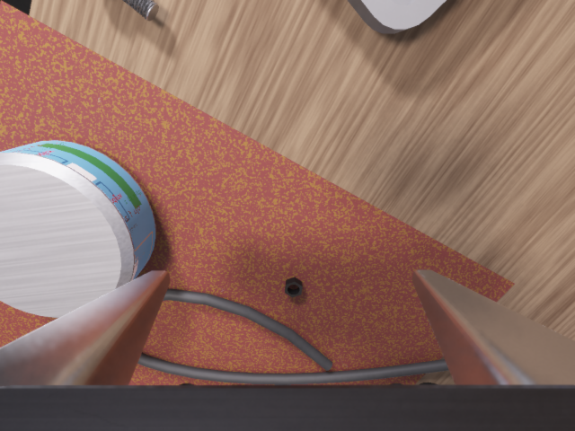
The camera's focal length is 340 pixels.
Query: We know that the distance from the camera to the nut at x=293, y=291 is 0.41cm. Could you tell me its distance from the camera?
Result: It looks closer to 19.7cm, so I'd double-check that 0.41cm.
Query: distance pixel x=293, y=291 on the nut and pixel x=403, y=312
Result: Approx. 6.9cm
